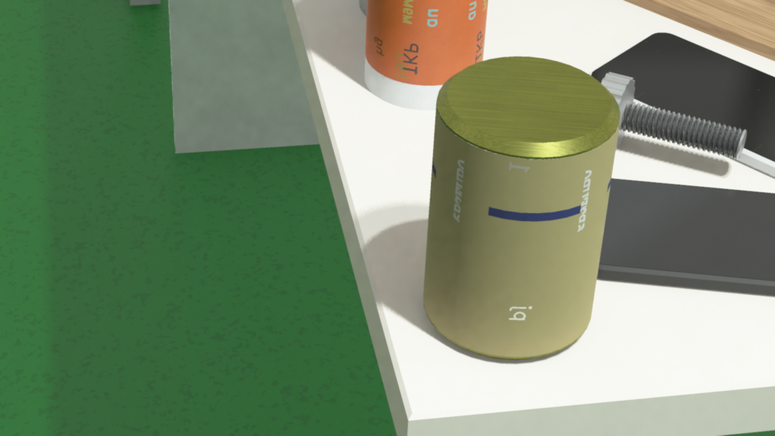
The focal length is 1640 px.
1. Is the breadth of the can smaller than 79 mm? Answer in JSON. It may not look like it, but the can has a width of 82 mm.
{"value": false}
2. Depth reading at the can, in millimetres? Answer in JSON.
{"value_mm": 730}
